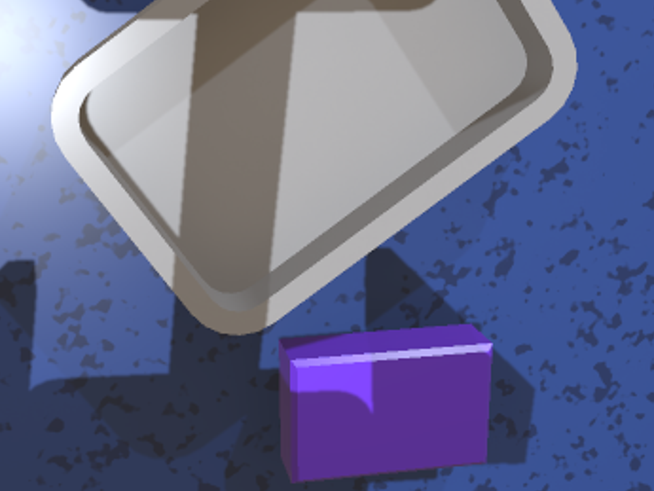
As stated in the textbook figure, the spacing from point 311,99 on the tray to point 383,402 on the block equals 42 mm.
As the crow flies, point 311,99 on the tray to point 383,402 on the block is 42 mm.
